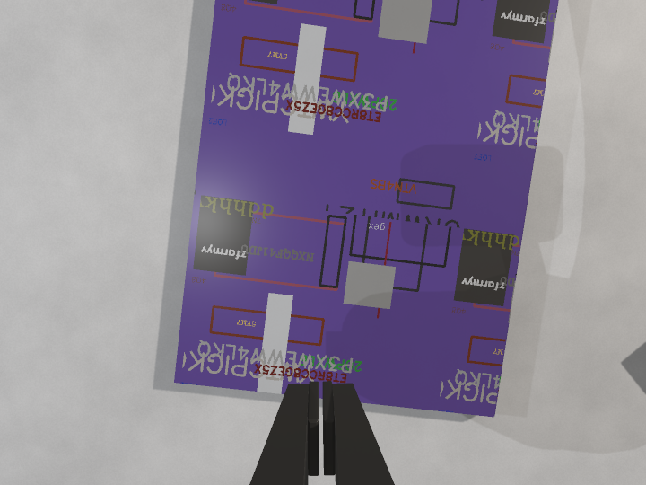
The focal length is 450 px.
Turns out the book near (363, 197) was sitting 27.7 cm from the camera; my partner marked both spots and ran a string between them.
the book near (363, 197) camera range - 27.7 cm
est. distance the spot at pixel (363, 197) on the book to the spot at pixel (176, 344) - 15.2 cm
